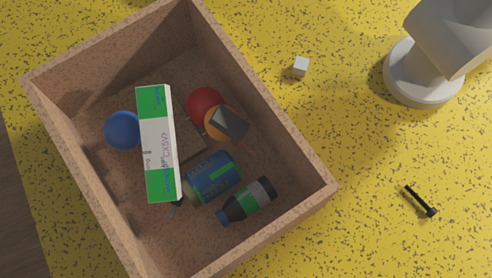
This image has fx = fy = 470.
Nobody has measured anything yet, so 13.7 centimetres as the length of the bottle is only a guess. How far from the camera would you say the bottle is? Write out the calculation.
Physical size ≈ 10.4 cm
Edges: (218, 220), (272, 185)
Size in the image = sqrt((272 - 218)^2 + (220 - 185)^2) = 64 px
Depth = focal length * physical size / size in the image = 470 * 10.4 / 64 = 76.4 cm
